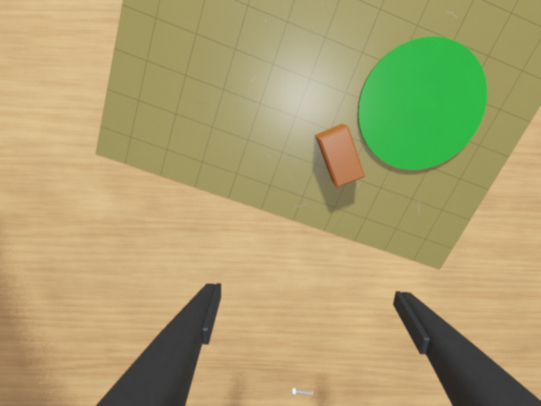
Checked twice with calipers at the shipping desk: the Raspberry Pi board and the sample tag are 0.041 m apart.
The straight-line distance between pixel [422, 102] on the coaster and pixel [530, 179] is 0.118 m.
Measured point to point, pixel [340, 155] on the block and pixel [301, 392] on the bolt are 0.255 m apart.
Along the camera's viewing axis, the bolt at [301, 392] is 0.328 m out.
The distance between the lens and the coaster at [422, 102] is 0.233 m.
